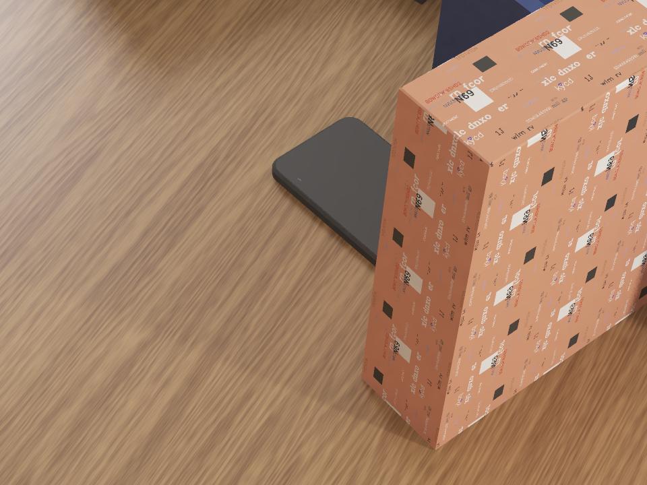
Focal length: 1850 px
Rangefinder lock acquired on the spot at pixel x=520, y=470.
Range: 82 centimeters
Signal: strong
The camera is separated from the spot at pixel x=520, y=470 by 82 centimeters.
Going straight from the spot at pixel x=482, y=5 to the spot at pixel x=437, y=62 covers 6 centimeters.
